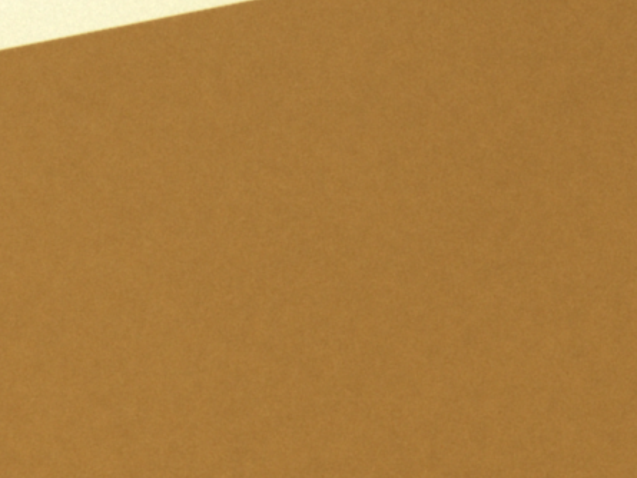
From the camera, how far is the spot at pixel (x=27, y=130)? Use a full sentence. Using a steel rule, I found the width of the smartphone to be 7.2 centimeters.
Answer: In camera coordinates, the spot at pixel (x=27, y=130) has a depth of 45.7 centimeters.
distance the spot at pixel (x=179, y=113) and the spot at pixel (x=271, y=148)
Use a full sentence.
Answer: From the spot at pixel (x=179, y=113) to the spot at pixel (x=271, y=148) it is 2.3 centimeters.
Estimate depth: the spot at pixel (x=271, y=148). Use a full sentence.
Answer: The camera is separated from the spot at pixel (x=271, y=148) by 47.9 centimeters.
